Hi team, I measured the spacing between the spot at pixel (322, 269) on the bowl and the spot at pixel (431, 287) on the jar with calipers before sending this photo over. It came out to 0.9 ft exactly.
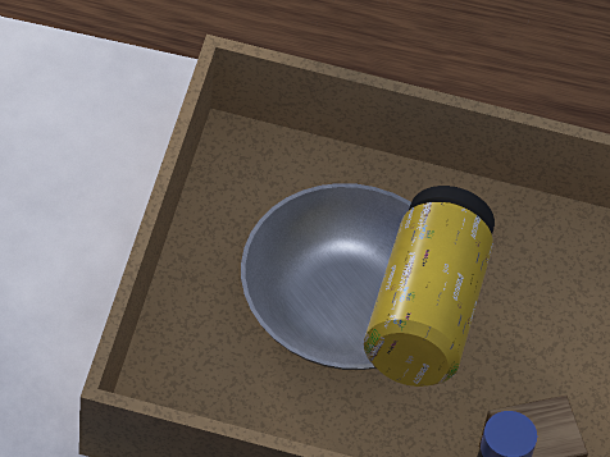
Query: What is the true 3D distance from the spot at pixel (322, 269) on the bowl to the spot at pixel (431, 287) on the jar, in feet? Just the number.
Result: 0.9
